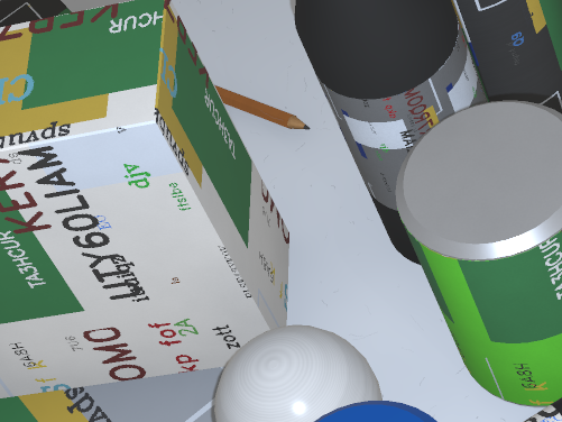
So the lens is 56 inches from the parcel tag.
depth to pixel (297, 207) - 36 inches
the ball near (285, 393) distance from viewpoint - 31 inches
